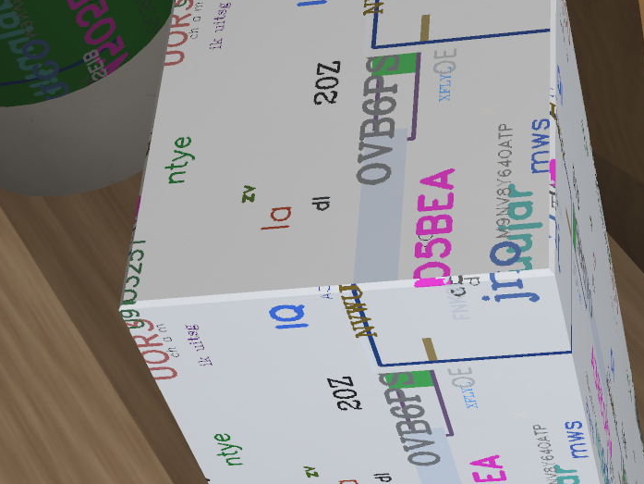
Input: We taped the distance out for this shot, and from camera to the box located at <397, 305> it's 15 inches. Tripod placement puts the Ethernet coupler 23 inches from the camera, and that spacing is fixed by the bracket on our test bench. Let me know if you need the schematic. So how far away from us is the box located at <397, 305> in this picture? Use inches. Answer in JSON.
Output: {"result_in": 15}
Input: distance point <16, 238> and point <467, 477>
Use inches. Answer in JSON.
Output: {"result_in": 15}
